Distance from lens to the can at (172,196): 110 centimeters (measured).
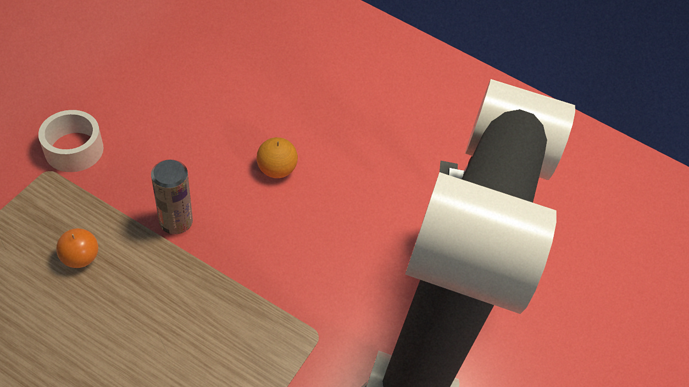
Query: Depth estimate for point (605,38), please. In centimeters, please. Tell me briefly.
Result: The z-distance from the camera to point (605,38) is 263 cm.
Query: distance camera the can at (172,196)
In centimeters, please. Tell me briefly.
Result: The camera is separated from the can at (172,196) by 110 cm.
